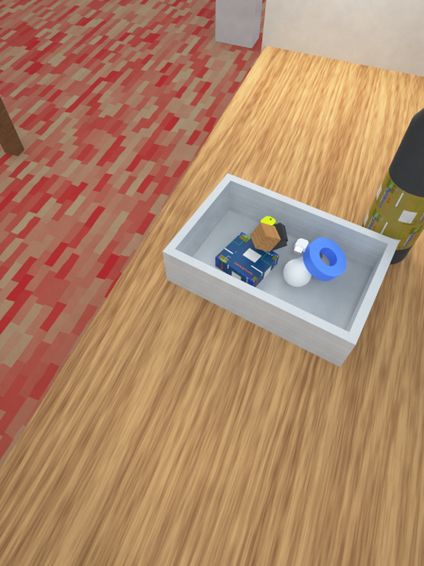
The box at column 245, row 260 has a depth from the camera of 650 millimetres.
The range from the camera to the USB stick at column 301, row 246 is 623 millimetres.
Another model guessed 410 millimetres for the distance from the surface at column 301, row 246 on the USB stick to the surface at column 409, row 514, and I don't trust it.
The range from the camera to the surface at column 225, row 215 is 740 millimetres.
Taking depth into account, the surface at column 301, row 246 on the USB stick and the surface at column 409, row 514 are 375 millimetres apart.
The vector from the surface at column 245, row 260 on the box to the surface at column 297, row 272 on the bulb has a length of 85 millimetres.
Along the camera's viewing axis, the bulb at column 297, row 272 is 620 millimetres out.
